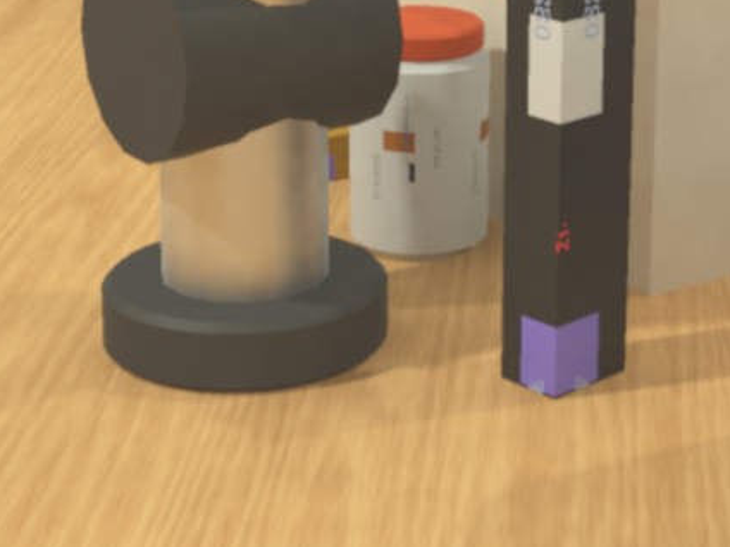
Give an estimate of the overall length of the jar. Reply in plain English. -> Roughly 13.8 centimeters.
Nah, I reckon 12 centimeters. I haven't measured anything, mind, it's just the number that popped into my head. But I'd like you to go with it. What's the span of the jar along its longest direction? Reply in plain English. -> Estimated 13.8 centimeters.
